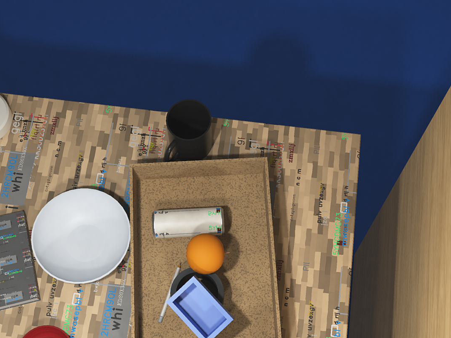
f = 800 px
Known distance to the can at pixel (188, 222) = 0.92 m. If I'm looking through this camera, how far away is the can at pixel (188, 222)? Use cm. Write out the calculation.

Distance from the camera ≈ 92.0 cm (as stated)
No estimate is needed, so the answer is 92.0 cm.
